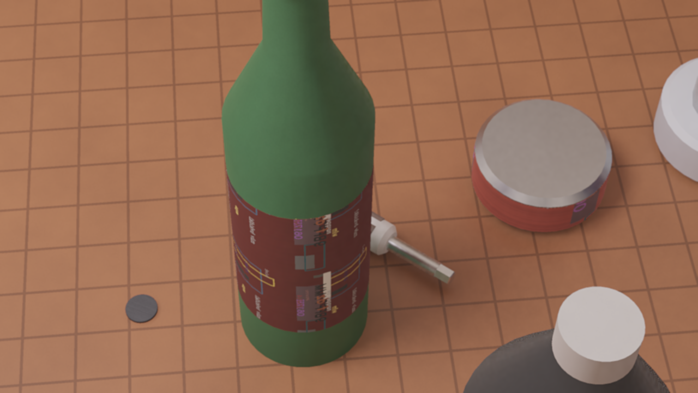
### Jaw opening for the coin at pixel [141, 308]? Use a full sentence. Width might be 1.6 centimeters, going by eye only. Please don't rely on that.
In reality, the coin at pixel [141, 308] is 1.9 centimeters wide.

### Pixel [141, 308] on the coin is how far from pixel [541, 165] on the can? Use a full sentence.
Measured point to point, pixel [541, 165] on the can and pixel [141, 308] on the coin are 25.7 centimeters apart.

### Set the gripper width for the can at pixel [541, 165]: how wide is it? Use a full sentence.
Width-wise, the can at pixel [541, 165] comes in at 8.3 centimeters.

